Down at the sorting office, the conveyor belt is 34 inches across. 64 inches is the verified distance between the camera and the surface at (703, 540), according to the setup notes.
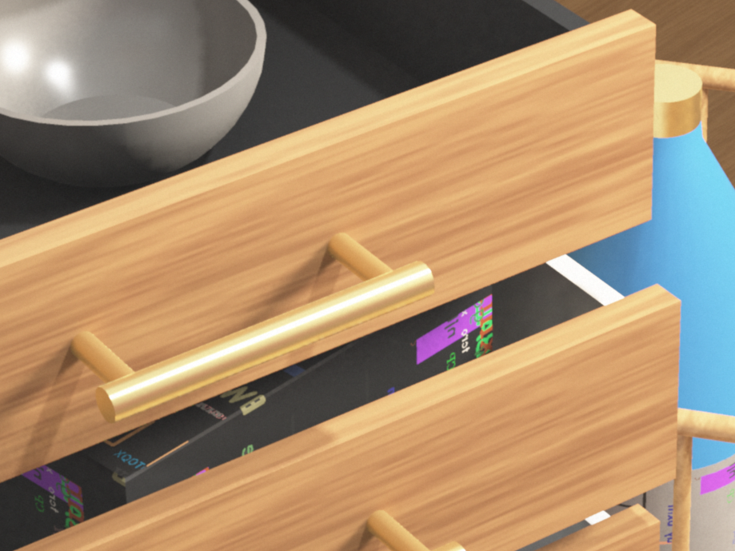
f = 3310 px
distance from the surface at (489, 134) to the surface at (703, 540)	19.1 inches
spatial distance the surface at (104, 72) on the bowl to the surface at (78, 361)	9.5 inches
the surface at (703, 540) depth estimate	64 inches
